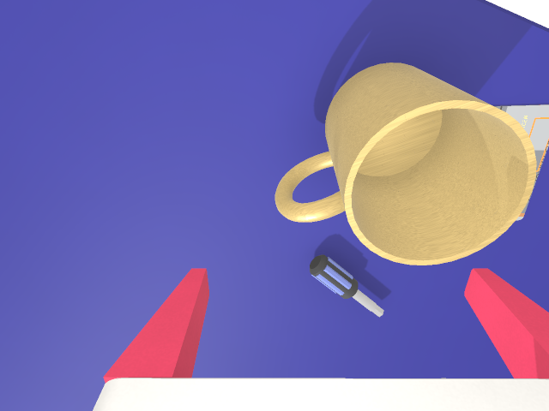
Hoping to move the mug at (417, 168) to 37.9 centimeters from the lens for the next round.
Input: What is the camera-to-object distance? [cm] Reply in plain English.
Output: Estimated at 24 centimeters.
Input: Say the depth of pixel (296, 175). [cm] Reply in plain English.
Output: 21.8 centimeters from the camera.
